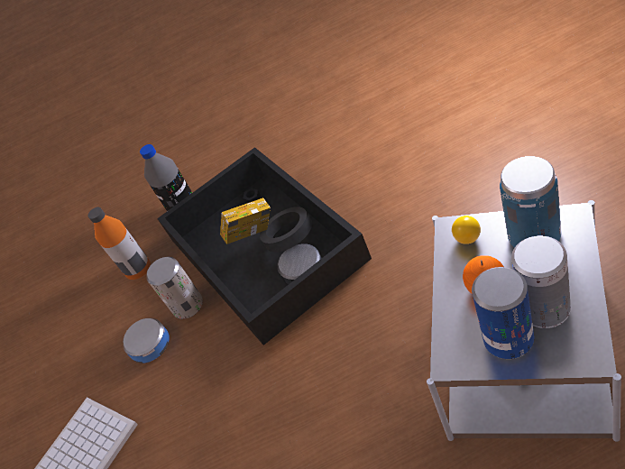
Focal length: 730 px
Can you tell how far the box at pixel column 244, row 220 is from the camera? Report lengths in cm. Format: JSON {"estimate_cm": 138.7}
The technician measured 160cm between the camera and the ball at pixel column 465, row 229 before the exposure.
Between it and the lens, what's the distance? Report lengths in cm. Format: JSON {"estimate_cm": 160}
